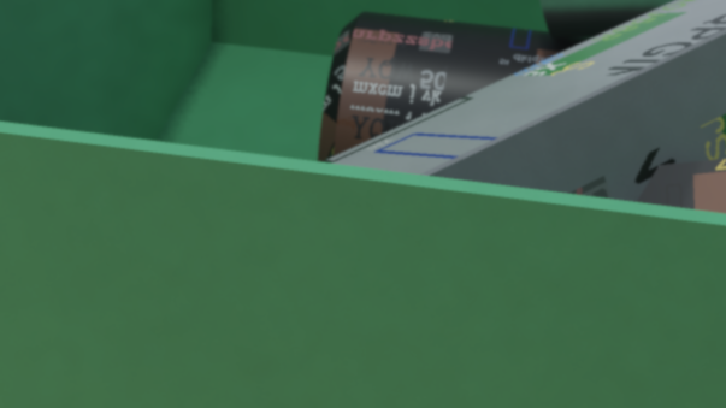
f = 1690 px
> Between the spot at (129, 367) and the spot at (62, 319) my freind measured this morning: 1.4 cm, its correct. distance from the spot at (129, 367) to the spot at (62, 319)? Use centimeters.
1.4 cm.
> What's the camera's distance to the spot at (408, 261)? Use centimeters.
26.4 cm.
